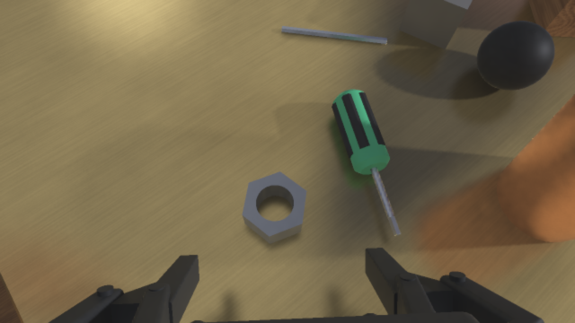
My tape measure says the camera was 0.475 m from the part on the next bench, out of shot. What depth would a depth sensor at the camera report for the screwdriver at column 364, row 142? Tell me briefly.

The z-distance from the camera to the screwdriver at column 364, row 142 is 0.213 m.

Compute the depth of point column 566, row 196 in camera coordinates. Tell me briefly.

The distance from the camera to point column 566, row 196 is 0.17 m.

